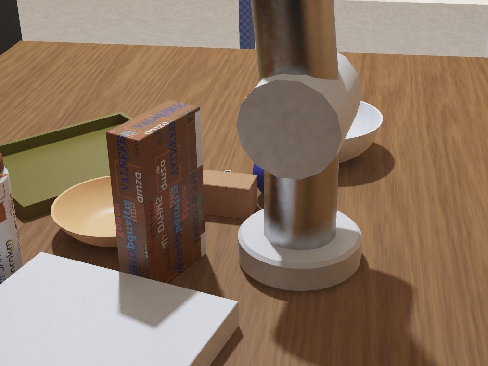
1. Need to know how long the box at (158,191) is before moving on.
17.7 cm
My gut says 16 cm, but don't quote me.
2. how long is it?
17.7 cm
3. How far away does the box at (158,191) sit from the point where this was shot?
77.3 cm
